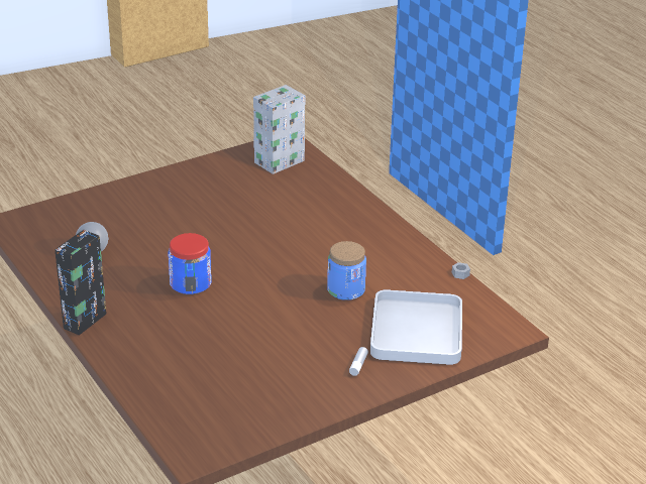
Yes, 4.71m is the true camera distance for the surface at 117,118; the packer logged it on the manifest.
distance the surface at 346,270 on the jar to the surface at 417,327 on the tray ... 0.18m
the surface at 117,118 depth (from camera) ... 4.71m
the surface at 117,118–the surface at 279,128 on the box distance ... 1.77m
